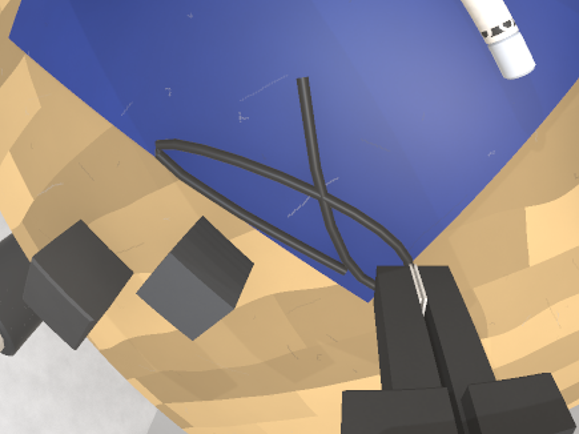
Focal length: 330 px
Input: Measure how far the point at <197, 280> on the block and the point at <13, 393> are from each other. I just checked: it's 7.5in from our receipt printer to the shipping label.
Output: around 15.6in
